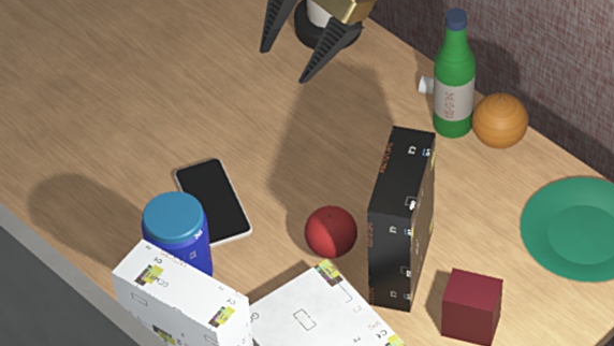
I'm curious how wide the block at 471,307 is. The block at 471,307: about 0.08 m.
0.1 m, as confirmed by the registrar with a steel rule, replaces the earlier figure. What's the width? It's 0.1 m.
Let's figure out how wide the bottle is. 0.07 m
